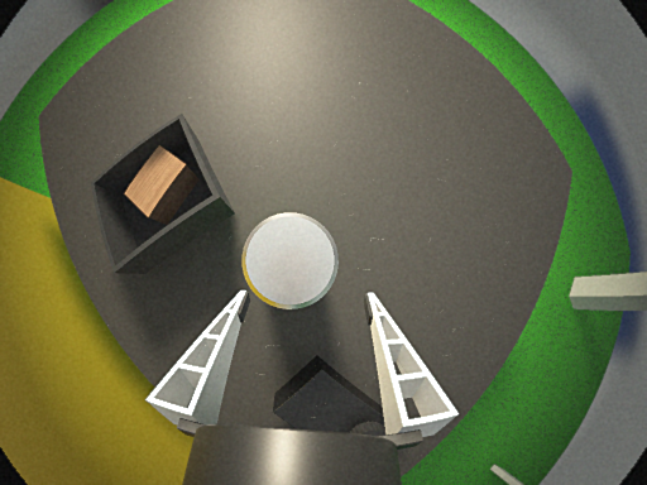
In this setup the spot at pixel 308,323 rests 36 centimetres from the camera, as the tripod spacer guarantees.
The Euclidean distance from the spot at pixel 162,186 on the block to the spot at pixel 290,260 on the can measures 23.9 centimetres.
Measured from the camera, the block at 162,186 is 29.1 centimetres away.
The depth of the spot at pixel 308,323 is 36 centimetres.
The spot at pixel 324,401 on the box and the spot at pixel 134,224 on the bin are 43.1 centimetres apart.
